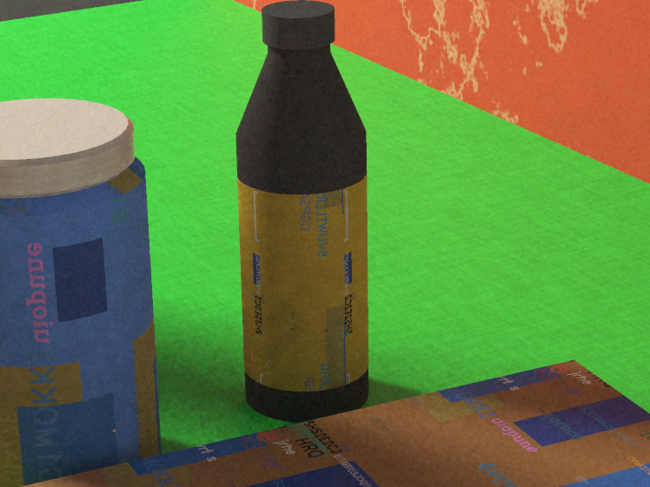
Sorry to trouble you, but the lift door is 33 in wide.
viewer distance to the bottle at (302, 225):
28.3 in
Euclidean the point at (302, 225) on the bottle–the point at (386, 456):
4.3 in
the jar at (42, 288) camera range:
25.2 in
